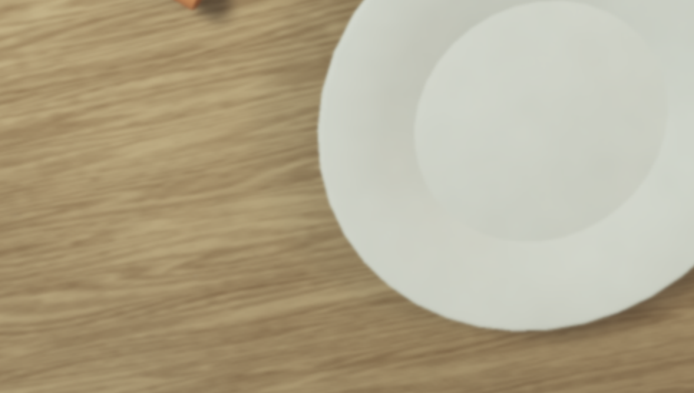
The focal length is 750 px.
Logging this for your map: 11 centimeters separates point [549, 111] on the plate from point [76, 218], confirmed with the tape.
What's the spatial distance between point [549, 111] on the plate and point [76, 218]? Straight line: 11 centimeters.
